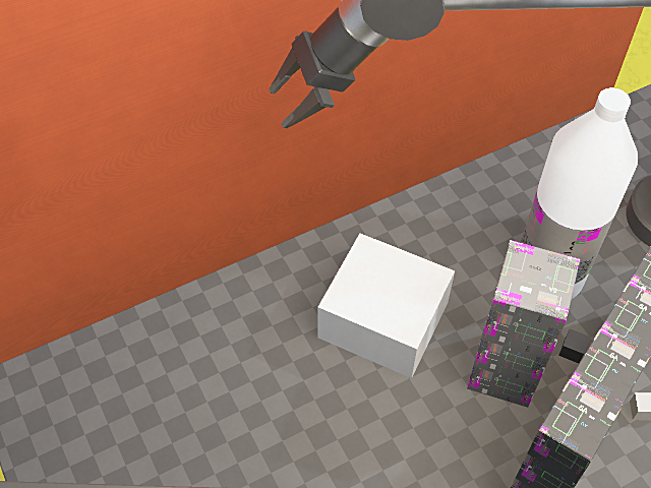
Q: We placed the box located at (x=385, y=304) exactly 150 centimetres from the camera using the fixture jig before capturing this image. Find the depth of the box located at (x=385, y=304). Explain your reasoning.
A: Distance from the camera ≈ 150.0 cm (as stated)
So the depth is 150.0 cm.
